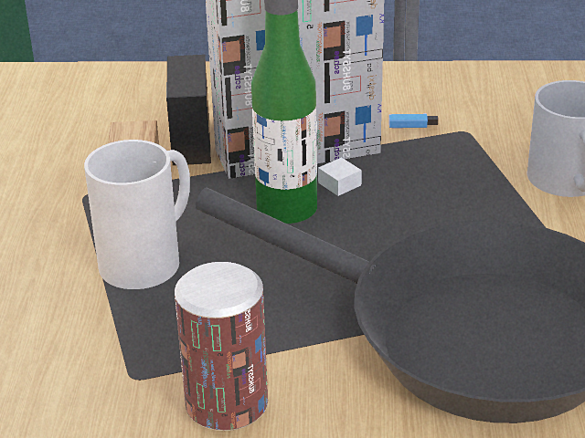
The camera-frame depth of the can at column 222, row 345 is 91 centimetres.
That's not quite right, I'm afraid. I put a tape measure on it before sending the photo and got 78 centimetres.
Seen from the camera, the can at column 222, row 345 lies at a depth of 78 centimetres.
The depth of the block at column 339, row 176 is 105.3 centimetres.
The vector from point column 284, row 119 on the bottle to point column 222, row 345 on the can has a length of 24.8 centimetres.
